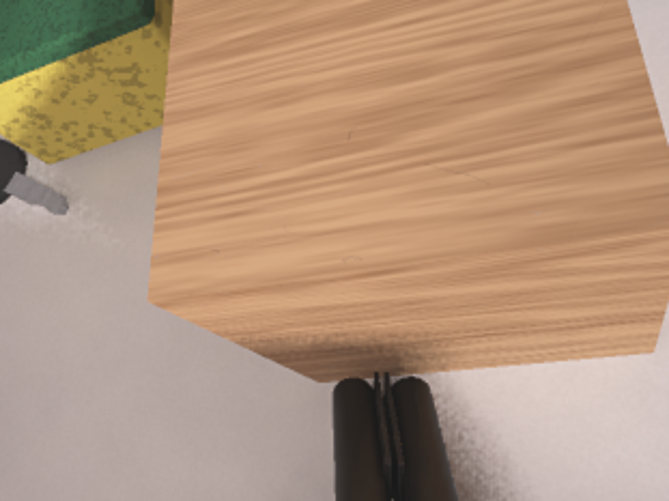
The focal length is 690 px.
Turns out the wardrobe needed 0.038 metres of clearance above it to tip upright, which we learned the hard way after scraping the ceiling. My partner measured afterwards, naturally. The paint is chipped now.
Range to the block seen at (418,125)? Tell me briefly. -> I'd estimate 0.08 metres.
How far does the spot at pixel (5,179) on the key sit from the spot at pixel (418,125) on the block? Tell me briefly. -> Around 0.144 metres, point to point.
